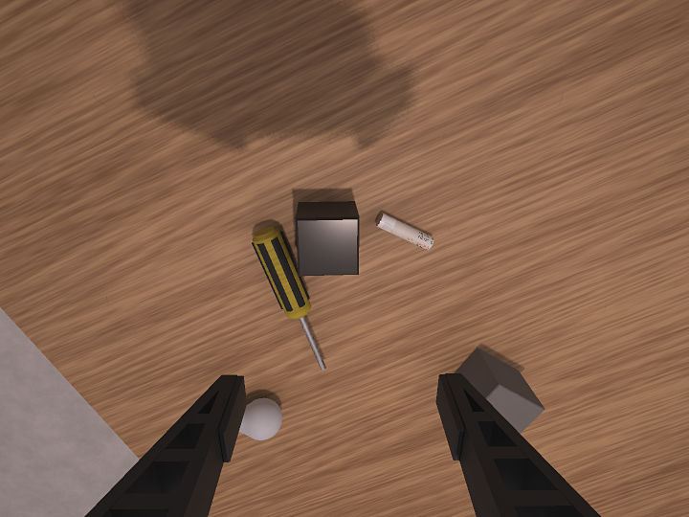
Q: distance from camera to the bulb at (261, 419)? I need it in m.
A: about 0.333 metres
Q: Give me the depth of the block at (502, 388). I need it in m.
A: about 0.308 metres
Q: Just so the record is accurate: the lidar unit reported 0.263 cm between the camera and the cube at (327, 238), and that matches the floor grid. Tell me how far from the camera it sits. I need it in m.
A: It looks closer to 0.263 metres, so I'd double-check that 0.263 cm.
